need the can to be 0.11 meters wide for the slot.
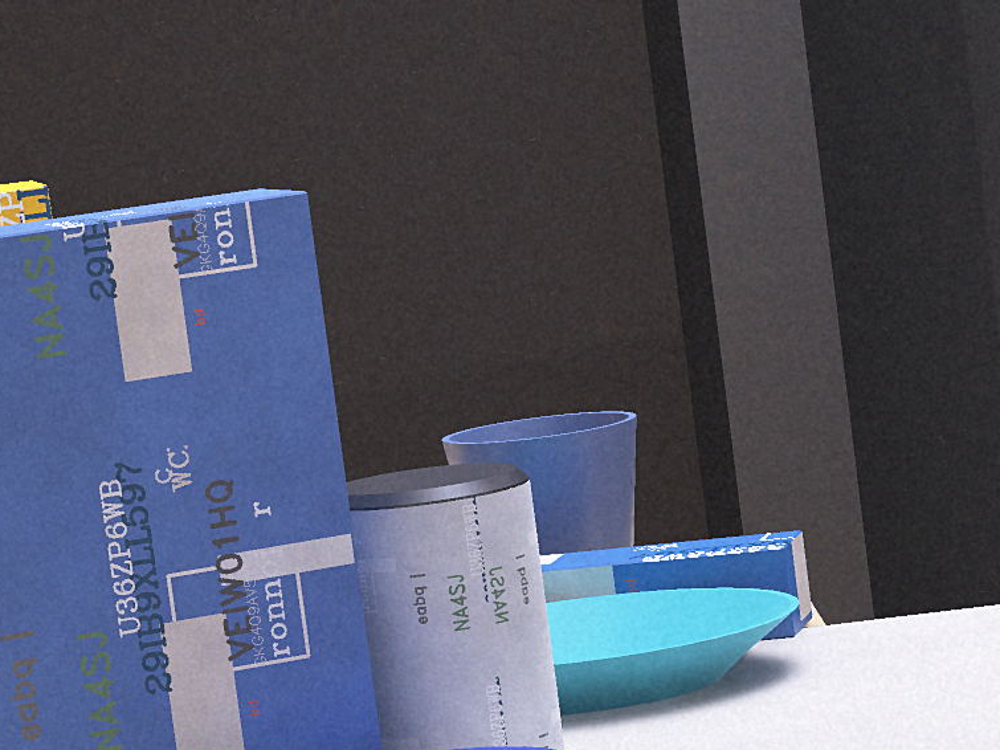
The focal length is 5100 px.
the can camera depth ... 1.75 meters.
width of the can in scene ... 0.06 meters.
